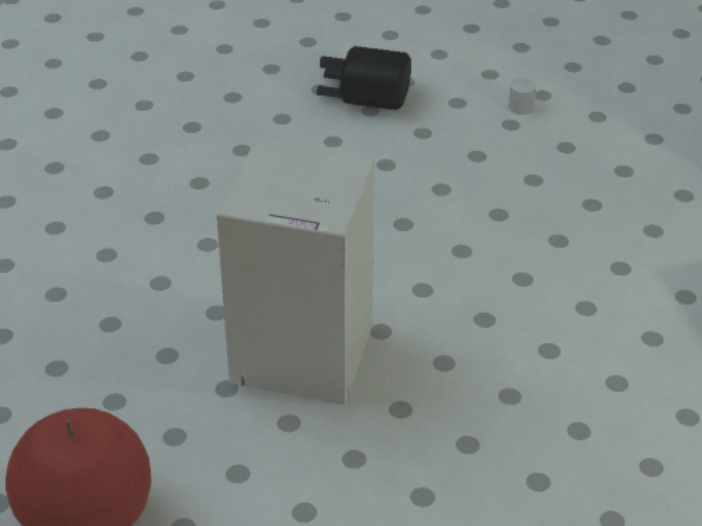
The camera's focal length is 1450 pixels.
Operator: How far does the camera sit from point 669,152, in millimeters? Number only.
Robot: 995
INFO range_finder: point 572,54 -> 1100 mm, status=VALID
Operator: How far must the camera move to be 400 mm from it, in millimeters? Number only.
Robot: 700
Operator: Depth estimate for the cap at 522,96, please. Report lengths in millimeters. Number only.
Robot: 1031
